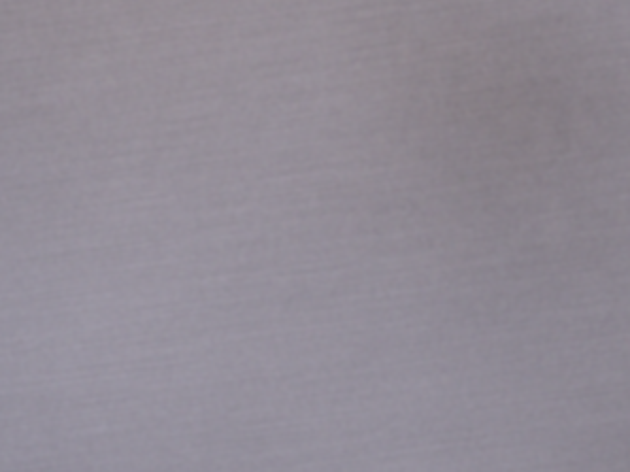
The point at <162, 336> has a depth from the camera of 26.6cm.
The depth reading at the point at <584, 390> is 25.1cm.
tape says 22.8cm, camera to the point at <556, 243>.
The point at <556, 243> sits 22.8cm from the camera.
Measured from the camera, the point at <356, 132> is 23.1cm away.
